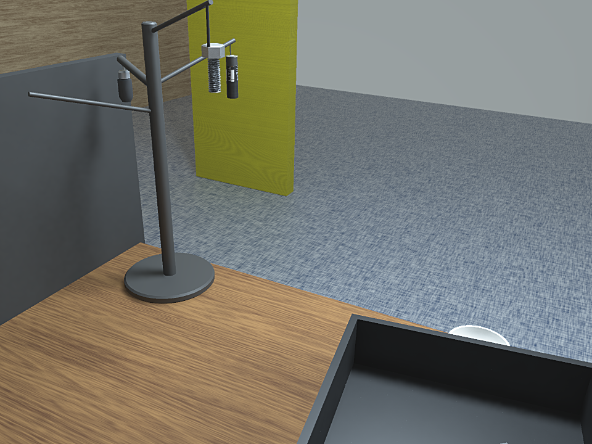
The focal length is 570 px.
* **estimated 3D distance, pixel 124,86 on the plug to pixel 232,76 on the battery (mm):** 164
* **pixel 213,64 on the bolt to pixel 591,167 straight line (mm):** 3443
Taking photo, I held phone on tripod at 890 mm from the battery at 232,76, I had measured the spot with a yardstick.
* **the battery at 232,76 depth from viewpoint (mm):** 890
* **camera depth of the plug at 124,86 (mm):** 865
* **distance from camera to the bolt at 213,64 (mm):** 706
